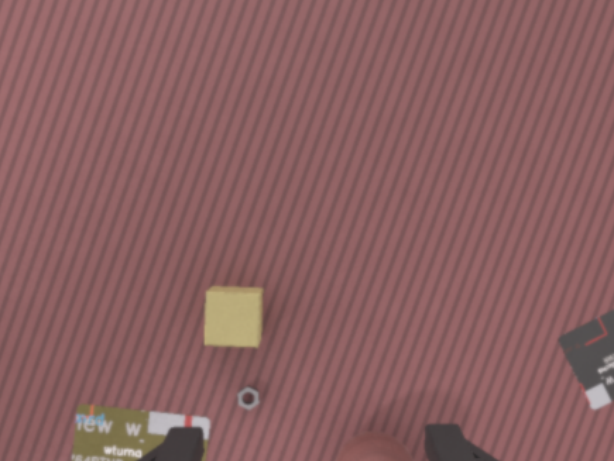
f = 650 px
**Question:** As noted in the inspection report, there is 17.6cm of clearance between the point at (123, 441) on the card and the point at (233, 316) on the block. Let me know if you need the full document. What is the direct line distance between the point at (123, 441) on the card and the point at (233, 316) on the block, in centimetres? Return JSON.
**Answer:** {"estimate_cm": 17.6}

